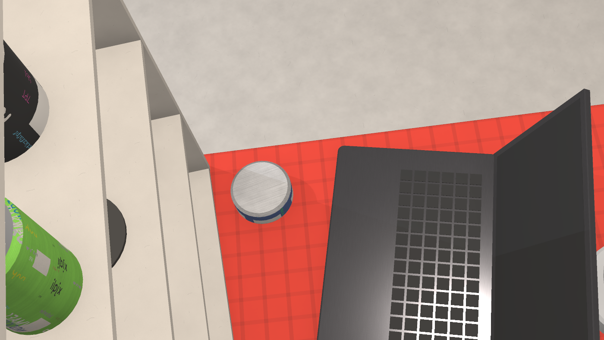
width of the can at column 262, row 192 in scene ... 8.3 cm
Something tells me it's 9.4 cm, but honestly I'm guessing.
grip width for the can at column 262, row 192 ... 8.3 cm
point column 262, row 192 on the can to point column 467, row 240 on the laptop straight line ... 28.4 cm
